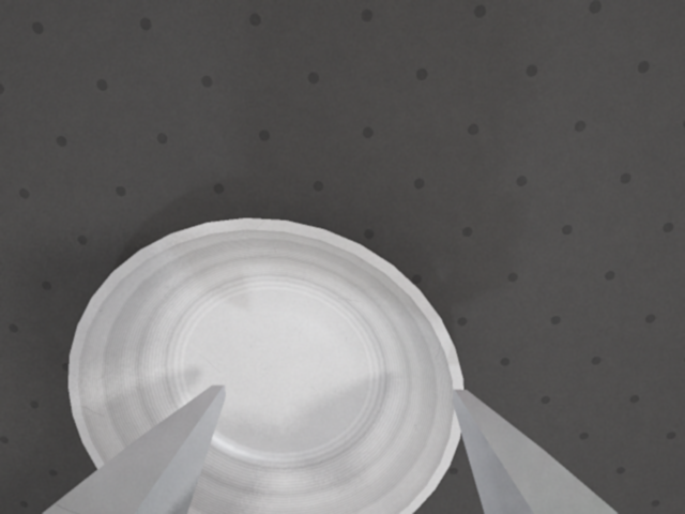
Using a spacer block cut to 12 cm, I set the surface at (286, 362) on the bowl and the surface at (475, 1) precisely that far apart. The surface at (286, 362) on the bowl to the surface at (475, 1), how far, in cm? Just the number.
12
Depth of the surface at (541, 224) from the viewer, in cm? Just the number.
13.2
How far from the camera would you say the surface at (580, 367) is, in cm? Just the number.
14.5
